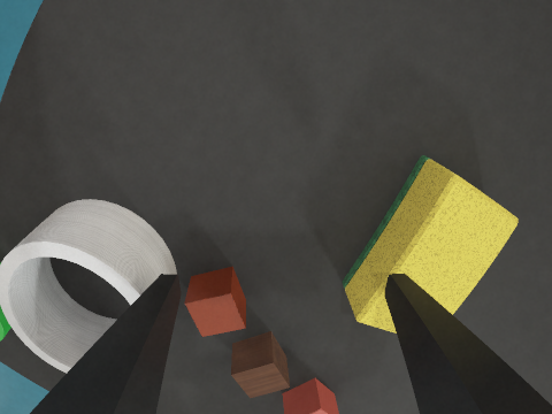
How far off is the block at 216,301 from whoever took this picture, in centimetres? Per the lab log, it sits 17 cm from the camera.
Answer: 17 cm
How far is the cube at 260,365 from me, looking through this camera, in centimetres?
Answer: 19 cm
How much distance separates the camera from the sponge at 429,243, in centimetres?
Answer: 15.2 cm
